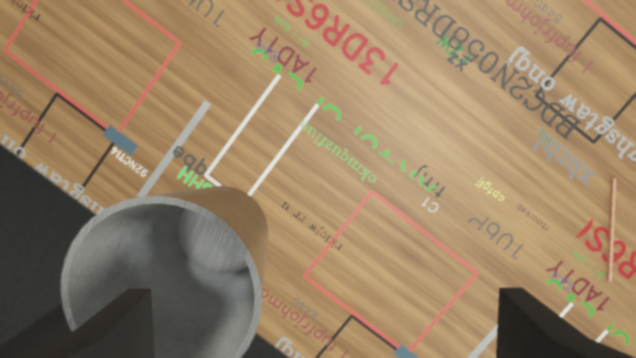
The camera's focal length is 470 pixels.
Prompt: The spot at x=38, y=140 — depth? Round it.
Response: 30 cm.

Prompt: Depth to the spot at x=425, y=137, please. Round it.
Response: 29 cm.

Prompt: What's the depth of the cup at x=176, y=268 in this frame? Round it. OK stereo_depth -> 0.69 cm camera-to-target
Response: I think there's been a mix-up: it looks like 29 cm, not 0.69 cm.

